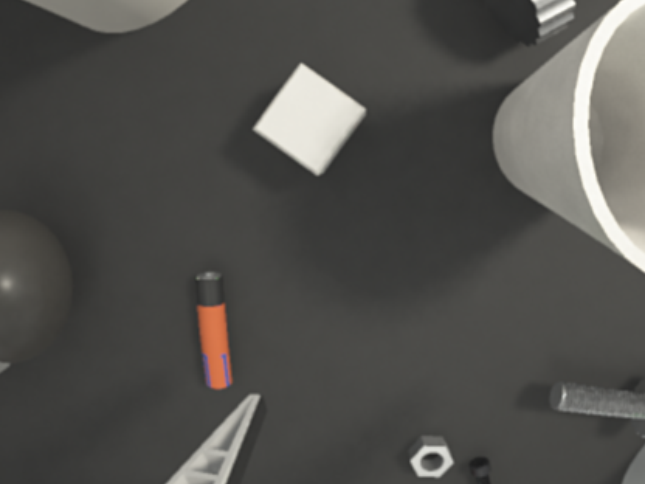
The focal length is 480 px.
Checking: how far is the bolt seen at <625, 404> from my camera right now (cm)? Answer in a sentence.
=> The bolt seen at <625, 404> sits about 16.2 centimetres away.
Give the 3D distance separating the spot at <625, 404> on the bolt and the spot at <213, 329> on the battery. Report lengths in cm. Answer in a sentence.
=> The distance is about 16.9 centimetres.
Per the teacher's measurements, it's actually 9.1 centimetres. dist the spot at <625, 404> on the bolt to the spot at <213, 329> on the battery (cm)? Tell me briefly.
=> From what you told me, 9.1 centimetres.
